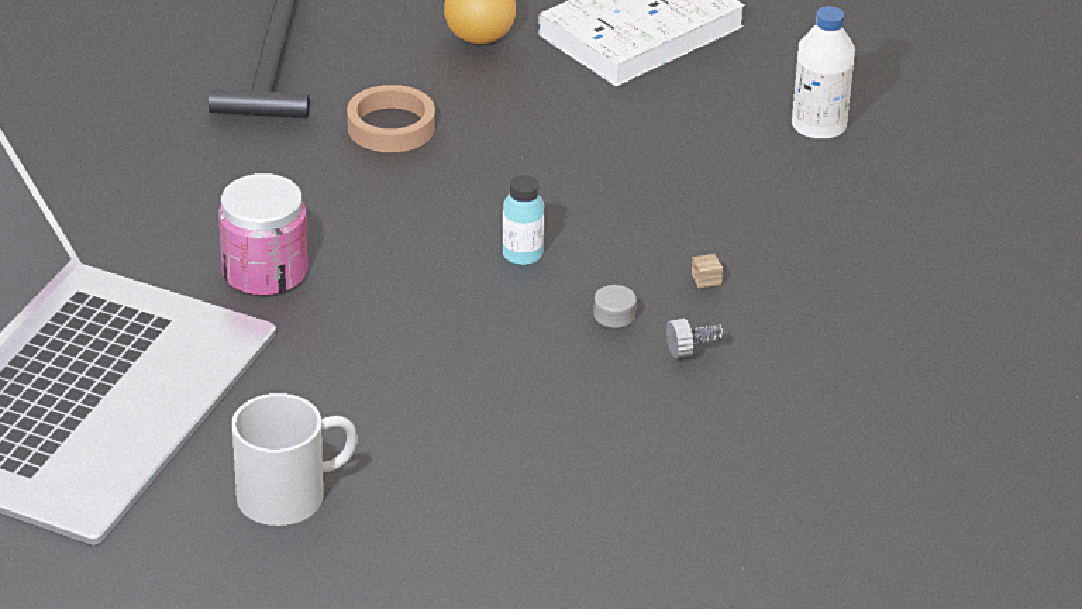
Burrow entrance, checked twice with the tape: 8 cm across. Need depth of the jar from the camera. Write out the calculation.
Real span: about 12.2 cm
Opposite edges: (259, 174), (266, 293)
Apparent span = sqrt((266 - 259)^2 + (293 - 174)^2) = 119 px
Focal length: about 2800 px
Depth = focal length * real span / apparent span = 2800 * 12.2 / 119 = 287.1 cm
